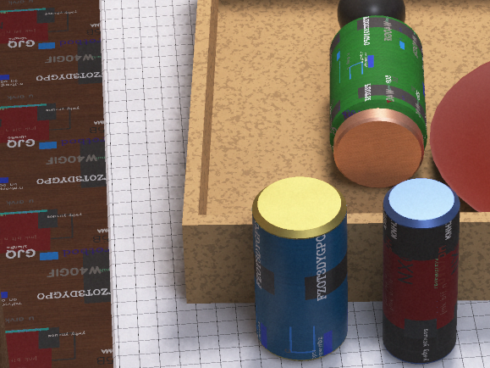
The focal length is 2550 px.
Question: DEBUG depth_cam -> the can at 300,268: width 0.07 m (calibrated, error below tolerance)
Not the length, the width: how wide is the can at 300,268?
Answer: The can at 300,268 has a width of 0.07 m.

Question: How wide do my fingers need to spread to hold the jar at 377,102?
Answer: For the jar at 377,102, the width is 0.08 m.

